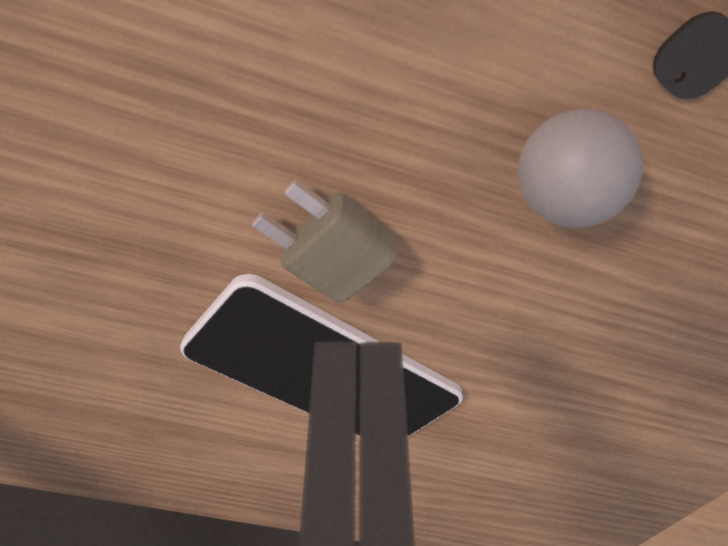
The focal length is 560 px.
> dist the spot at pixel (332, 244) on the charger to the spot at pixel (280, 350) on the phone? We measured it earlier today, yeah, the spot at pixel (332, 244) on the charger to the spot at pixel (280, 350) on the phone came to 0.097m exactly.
0.097m
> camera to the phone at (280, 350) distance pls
The depth is 0.313m.
